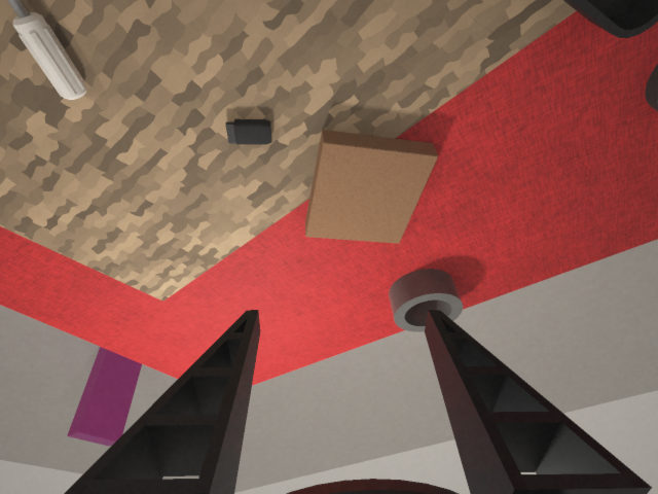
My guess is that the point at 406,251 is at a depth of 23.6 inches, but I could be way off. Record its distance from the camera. Approximately 22.3 inches.
